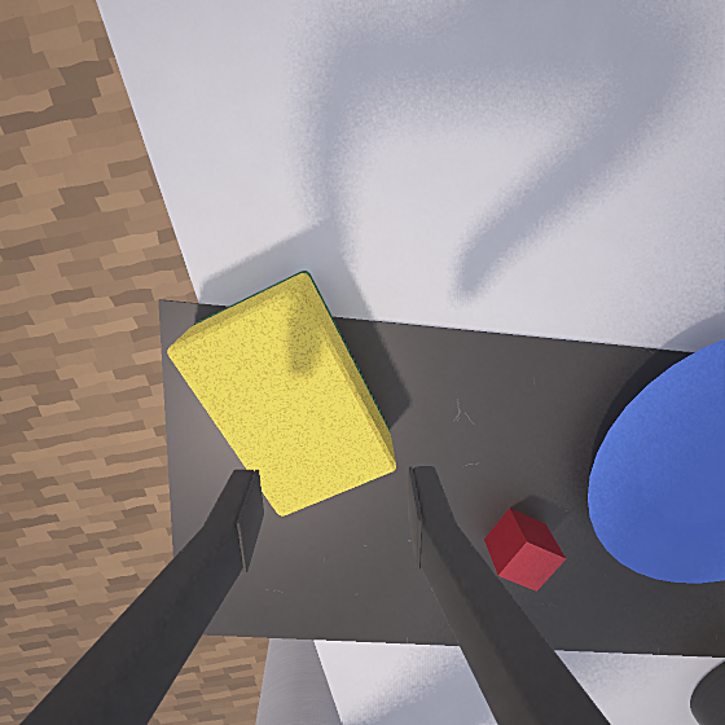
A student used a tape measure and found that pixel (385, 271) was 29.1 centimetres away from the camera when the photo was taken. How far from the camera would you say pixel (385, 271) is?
29.1 centimetres.
